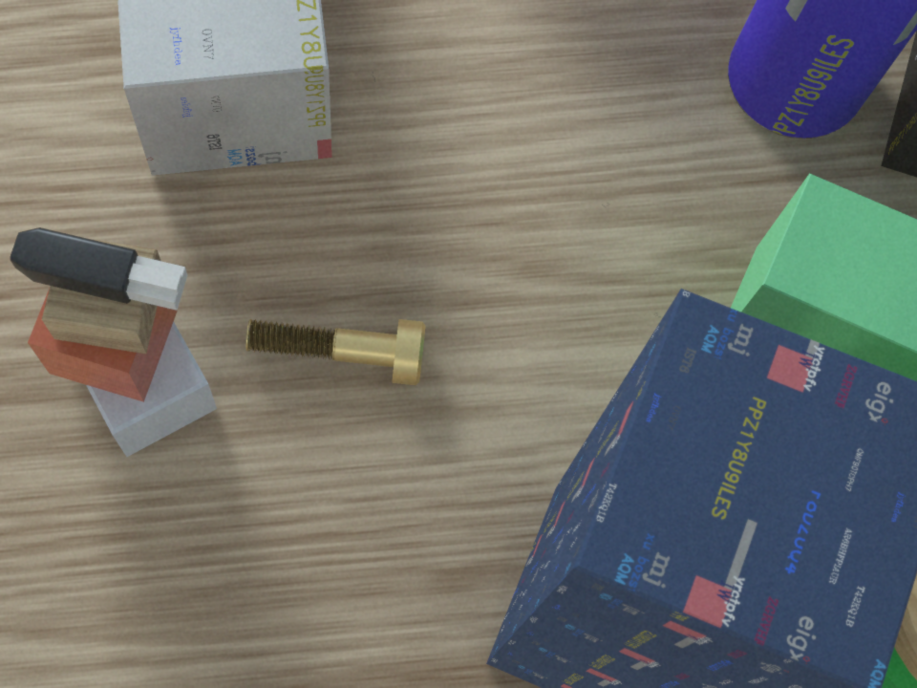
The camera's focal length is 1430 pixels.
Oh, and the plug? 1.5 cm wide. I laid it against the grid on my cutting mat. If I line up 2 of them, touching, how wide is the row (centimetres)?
3 cm
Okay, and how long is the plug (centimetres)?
5.1 cm
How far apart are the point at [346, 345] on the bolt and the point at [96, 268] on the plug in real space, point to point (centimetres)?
10.8 cm
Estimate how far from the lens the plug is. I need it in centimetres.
40.7 cm
